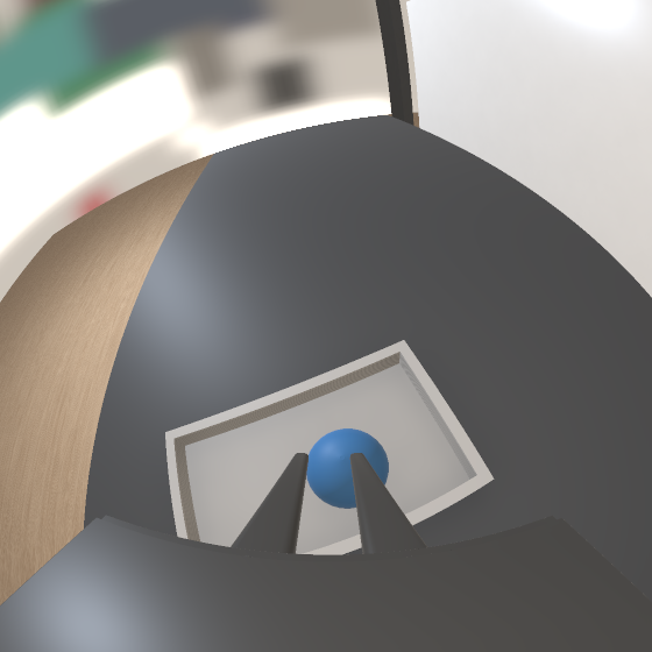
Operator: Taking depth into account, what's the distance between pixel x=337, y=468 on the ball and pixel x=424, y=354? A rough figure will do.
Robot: It's about 12 cm.
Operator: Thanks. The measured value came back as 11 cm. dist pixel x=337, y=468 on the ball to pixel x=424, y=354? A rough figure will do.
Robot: I get 11 cm.
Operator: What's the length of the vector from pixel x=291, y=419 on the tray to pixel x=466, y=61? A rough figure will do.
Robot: It comes to 80 cm.
